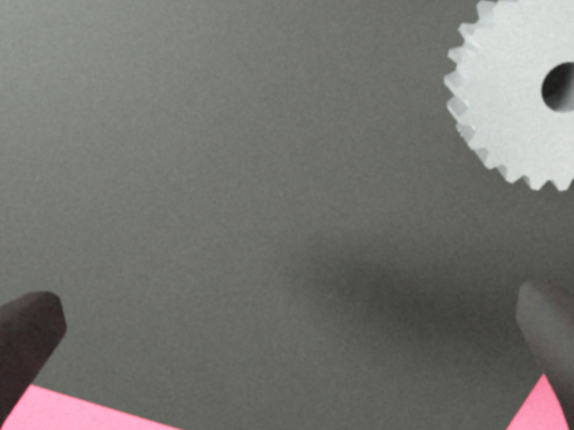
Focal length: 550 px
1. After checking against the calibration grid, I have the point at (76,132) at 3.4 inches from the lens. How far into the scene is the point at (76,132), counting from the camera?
3.4 inches
